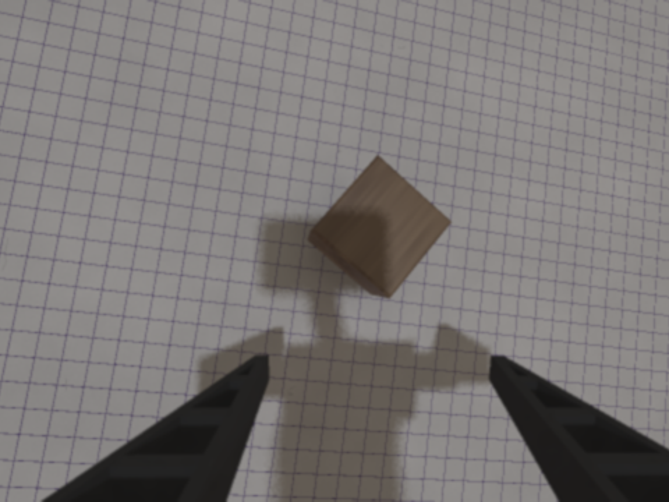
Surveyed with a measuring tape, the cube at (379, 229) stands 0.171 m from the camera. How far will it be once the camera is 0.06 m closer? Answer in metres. 0.111 m
